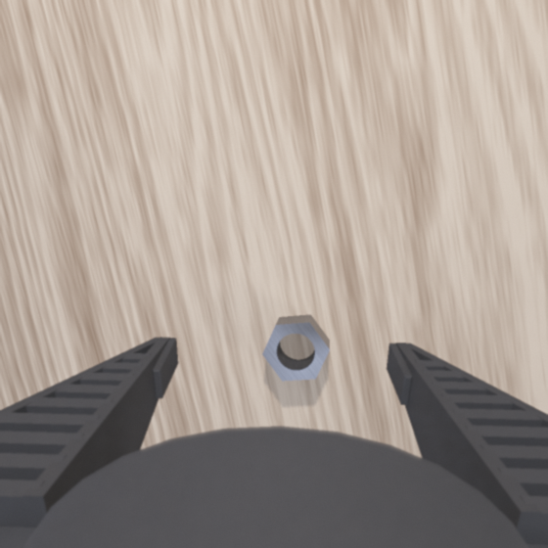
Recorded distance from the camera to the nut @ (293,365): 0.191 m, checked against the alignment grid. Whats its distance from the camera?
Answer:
0.191 m
